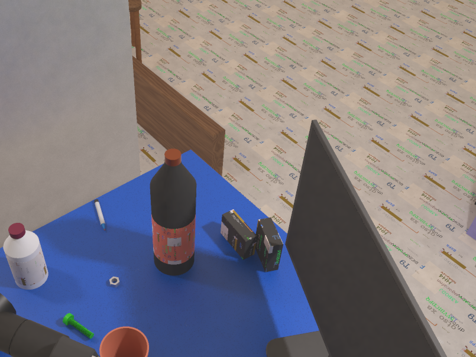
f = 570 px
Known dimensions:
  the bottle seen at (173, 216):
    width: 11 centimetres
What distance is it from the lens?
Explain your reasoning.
True span = 11.0 cm (as stated)
Edge pixels: (151, 211), (195, 211)
Span in the image = 195 - 151 = 44 px
Distance from the camera = focal length · true span / span in the image = 570 · 11.0 / 44 = 142.5 cm
